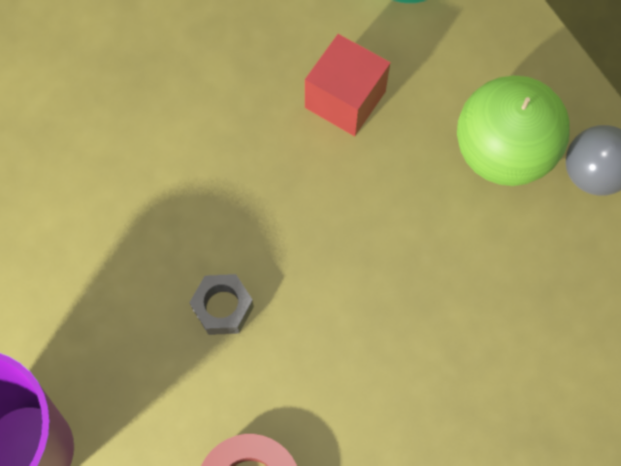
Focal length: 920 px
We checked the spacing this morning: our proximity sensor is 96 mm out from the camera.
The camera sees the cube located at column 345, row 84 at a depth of 561 mm.
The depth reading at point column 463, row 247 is 567 mm.
